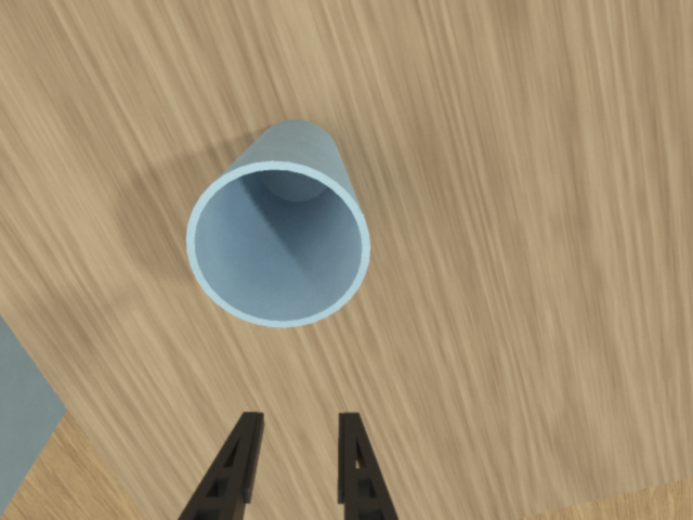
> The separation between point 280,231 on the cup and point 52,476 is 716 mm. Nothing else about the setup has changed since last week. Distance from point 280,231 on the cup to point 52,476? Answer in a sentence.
A straight line from point 280,231 on the cup to point 52,476 would be 716 mm long.
